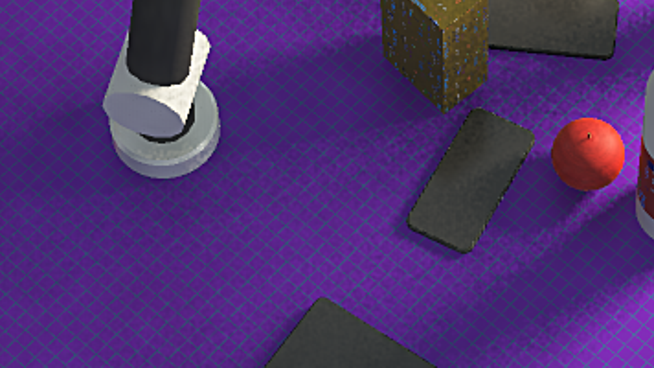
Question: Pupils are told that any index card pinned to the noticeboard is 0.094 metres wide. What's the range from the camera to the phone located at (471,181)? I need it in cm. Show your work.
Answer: True size: about 7.3 cm
Endpoints: (440, 162), (502, 198)
Size in the image = sqrt((502 - 440)^2 + (198 - 162)^2) = 72 px
Focal length: about 3190 px
Distance from the camera = focal length * true size / size in the image = 3190 * 7.3 / 72 = 323.4 cm
